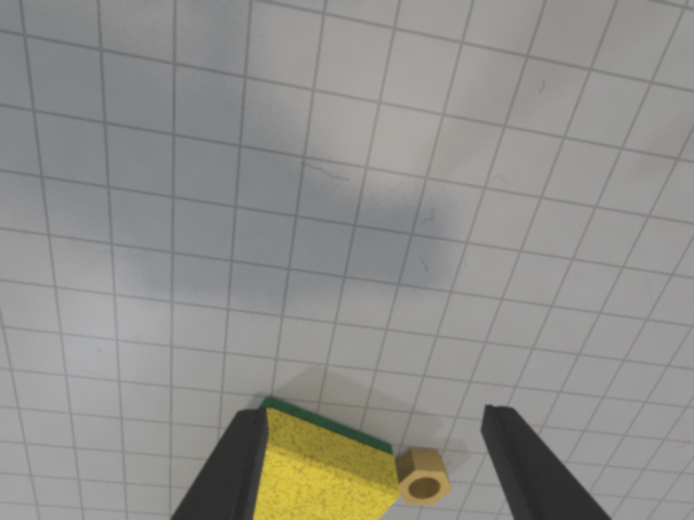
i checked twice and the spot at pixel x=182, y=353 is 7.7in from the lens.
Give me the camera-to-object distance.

No need to estimate: it's 7.7in.

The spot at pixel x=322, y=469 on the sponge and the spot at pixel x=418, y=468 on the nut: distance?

It comes to 2.2in.

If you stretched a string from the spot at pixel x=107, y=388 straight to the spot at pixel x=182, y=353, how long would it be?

Straight line: 1.7in.

